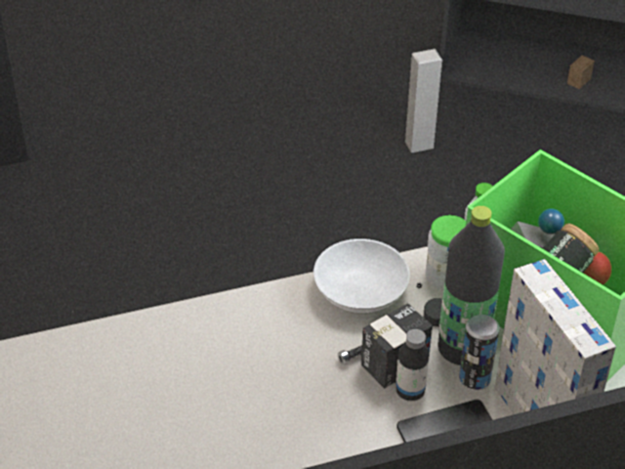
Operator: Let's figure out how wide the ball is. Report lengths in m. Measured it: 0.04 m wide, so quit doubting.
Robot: Based on your figure, 0.04 m.
